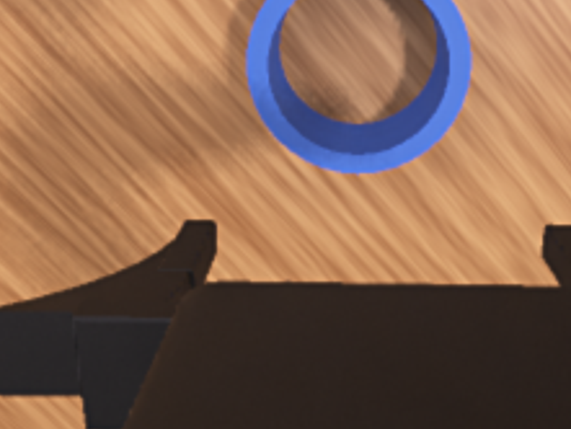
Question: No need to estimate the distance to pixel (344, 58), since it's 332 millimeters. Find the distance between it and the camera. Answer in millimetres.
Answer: 332mm

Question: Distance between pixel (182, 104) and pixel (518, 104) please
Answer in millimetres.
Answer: Approx. 171mm

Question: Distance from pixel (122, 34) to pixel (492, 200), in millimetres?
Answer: Approx. 208mm

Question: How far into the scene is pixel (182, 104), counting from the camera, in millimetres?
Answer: Approx. 350mm

